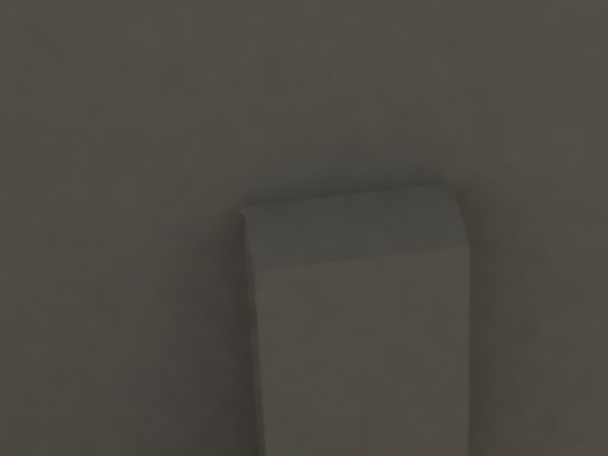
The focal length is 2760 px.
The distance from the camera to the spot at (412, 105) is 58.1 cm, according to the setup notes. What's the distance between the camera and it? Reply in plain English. No need to estimate: it's 58.1 cm.
